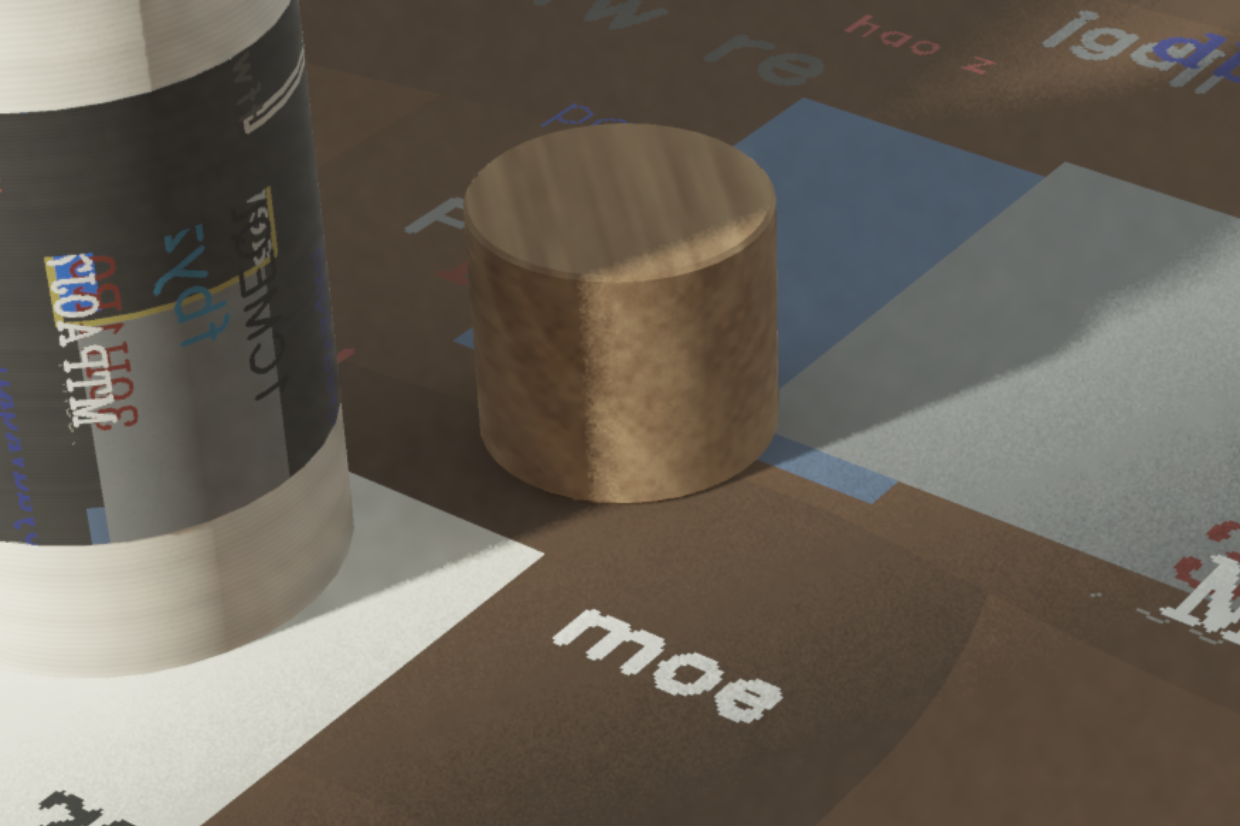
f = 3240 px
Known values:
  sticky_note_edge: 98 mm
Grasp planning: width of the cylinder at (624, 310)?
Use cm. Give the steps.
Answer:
Distance ≈ 31.6 cm
Endpoints: (472, 315), (777, 311)
Span in the image = √((777 - 472)² + (315 - 311)²) = 305 px
True span = distance · span in the image / focal length = 31.6 · 305 / 3240 = 3.0 cm
